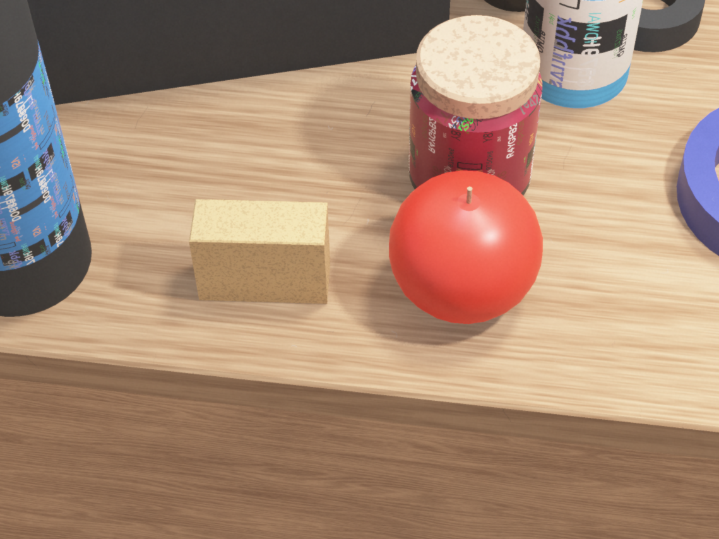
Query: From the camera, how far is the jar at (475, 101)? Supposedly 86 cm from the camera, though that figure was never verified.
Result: 71.7 cm
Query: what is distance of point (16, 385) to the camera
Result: 168.7 cm
